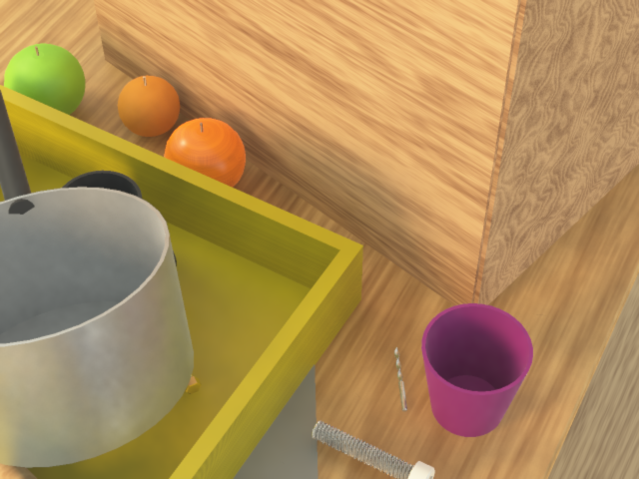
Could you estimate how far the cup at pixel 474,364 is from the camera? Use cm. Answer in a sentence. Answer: The camera sees the cup at pixel 474,364 at a depth of 97.2 cm.
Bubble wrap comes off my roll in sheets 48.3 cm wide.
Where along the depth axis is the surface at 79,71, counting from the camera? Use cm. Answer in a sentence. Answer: The surface at 79,71 is at a depth of 115.8 cm.
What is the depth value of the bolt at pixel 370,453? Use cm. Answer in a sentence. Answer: The camera is separated from the bolt at pixel 370,453 by 91.5 cm.
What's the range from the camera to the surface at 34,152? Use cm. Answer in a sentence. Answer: Relative to the camera, the surface at 34,152 sits at a depth of 113.5 cm.
